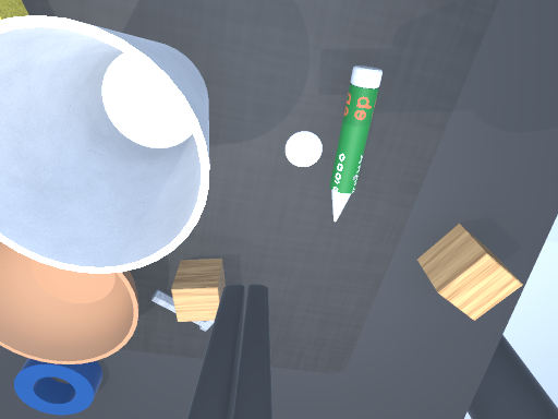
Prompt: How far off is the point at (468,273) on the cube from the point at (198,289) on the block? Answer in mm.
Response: 170 mm

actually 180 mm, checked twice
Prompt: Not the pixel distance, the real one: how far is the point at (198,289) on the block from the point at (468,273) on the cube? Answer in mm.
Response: 180 mm

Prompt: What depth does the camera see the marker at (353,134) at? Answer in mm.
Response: 231 mm

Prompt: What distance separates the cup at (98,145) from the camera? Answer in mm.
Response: 214 mm

